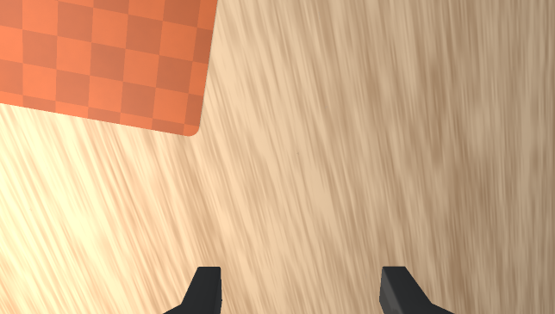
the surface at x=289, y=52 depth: 441mm
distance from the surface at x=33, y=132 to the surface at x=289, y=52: 285mm
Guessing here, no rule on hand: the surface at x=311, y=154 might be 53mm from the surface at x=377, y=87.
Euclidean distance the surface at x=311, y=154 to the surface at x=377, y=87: 99mm
